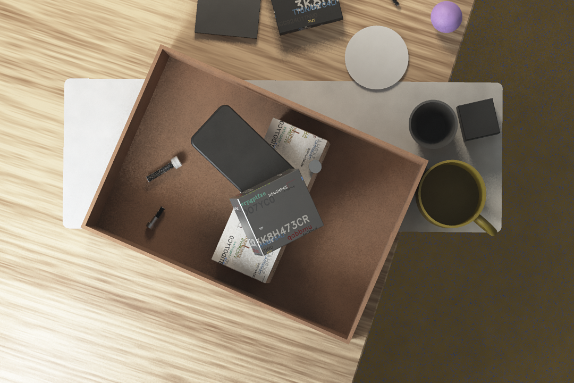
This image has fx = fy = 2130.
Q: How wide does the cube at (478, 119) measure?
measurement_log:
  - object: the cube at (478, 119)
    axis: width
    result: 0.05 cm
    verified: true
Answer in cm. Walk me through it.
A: 0.05 cm can't be right, so I'll go by the picture.
Distance from the camera ≈ 284.4 cm
Edge pixels: (460, 123), (495, 115)
Size in pixels = sqrt((495 - 460)^2 + (123 - 115)^2) = 36 px
Actual size = distance from the camera * size in pixels / focal length = 284.4 * 36 / 2130 = 4.8 cm
